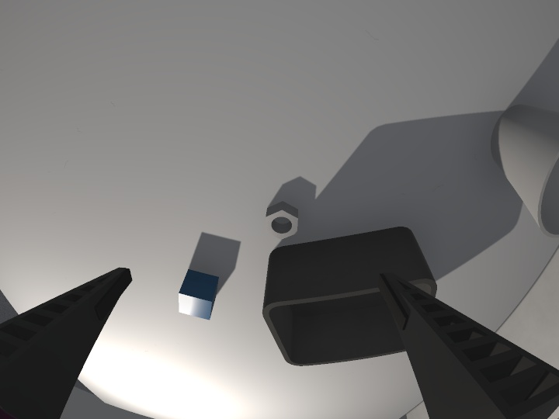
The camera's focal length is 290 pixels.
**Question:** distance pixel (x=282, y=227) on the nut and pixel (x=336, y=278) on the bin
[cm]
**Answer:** ~6.3 cm.

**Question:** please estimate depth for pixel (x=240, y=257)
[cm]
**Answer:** ~27.1 cm.

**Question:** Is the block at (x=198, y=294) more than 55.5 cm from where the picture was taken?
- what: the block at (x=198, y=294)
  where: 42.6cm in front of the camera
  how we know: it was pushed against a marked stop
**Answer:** No.

